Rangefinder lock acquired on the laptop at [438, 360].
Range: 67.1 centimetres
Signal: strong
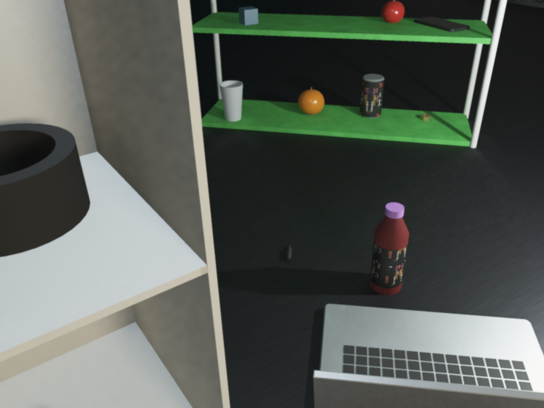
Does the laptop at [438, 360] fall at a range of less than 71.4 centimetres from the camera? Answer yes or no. Yes.
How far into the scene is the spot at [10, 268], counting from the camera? 27.6 centimetres from the camera.
